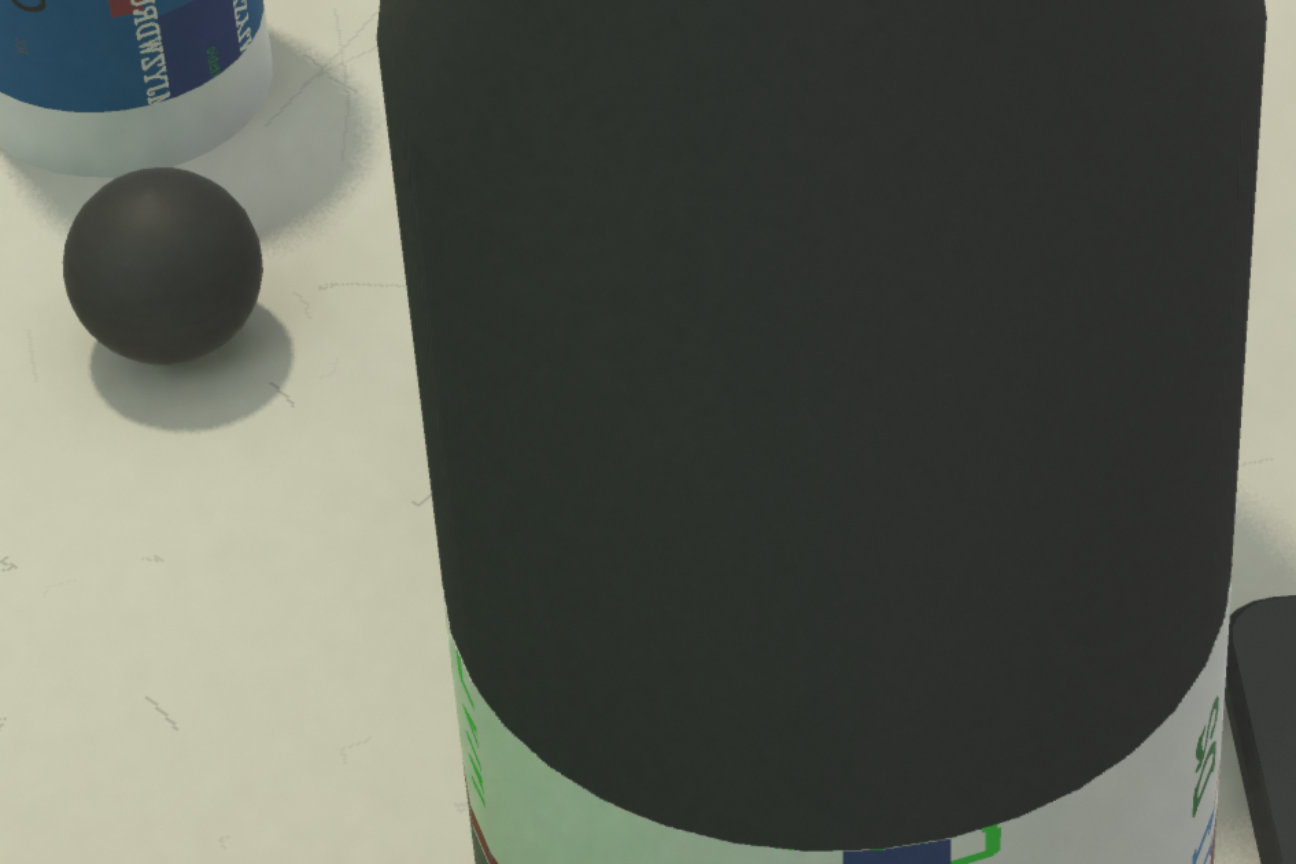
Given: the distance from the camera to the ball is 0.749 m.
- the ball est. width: 0.034 m
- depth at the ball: 0.749 m
